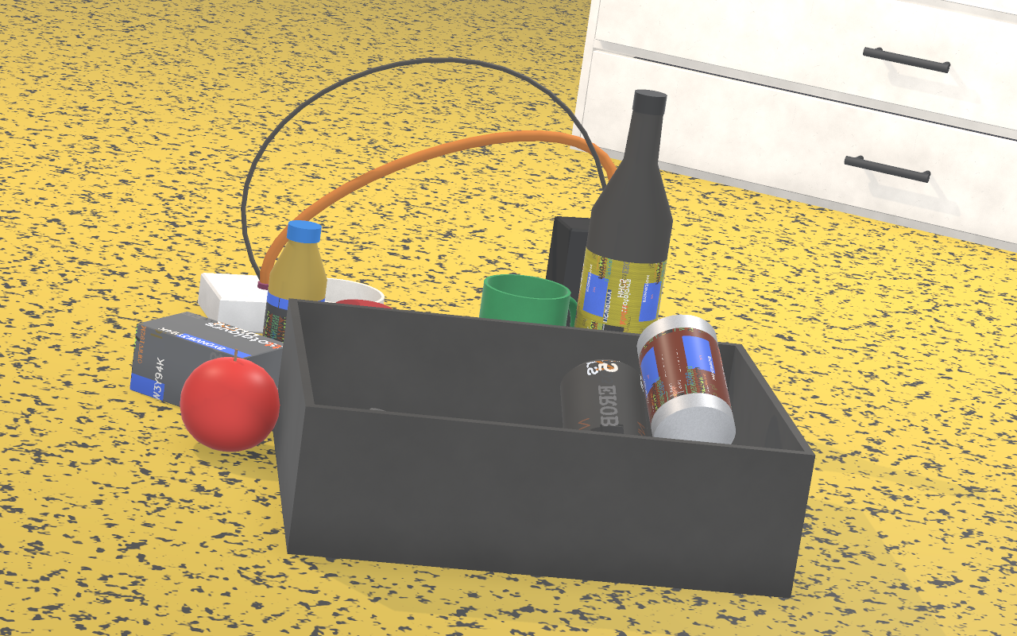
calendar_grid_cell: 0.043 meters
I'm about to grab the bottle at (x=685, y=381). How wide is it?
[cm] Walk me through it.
Distance from the camera ~ 233.6 cm
Edges: (644, 390), (723, 375)
Size in pixels = sqrt((723 - 644)**2 + (390 - 375)**2) = 80 px
Focal length ~ 2900 px
Actual size = distance from the camera * size in pixels / focal length = 233.6 * 80 / 2900 = 6.4 cm
